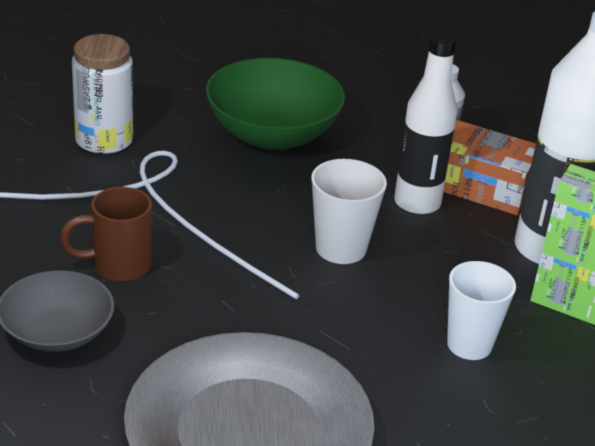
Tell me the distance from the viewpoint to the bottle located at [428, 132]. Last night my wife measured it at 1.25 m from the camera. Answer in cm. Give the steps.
Depth = 125.0 cm (given)
So the depth is 125.0 cm.
